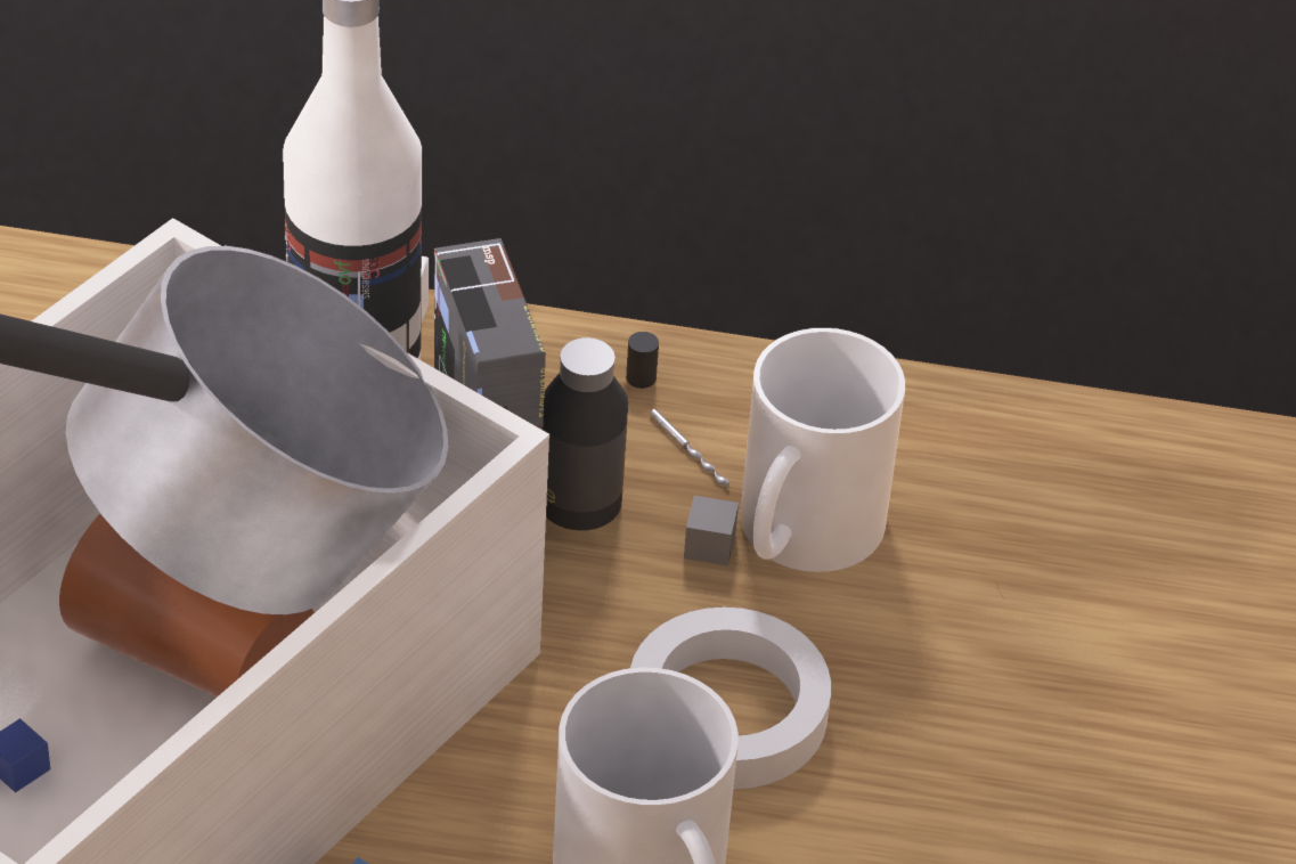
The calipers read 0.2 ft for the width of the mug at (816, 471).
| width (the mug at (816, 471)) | 0.2 ft |
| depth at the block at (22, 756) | 4.3 ft |
